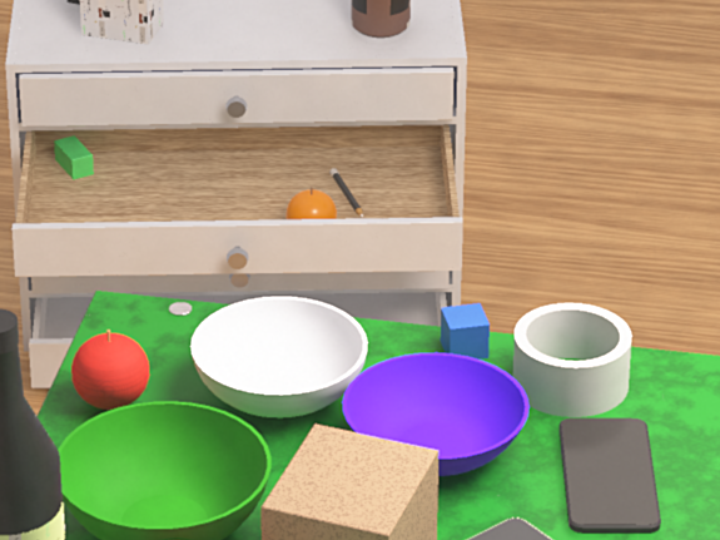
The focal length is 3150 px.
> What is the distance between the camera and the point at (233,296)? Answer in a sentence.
Its depth is about 4.37 m.
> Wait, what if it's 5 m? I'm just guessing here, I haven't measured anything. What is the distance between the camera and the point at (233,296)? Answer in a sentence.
It's roughly 4.37 m from the lens.
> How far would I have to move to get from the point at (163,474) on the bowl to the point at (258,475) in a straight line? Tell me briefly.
Around 0.09 m, point to point.
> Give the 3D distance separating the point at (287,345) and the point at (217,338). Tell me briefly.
About 0.06 m apart.
